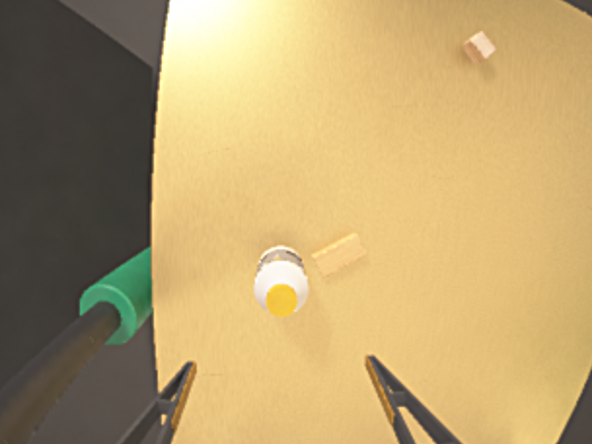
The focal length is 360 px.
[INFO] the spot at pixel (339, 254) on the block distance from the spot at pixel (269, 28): 11.5 inches.
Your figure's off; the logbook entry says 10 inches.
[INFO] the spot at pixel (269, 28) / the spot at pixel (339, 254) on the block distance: 10 inches.
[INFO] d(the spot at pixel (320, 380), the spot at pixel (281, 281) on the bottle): 7.4 inches.
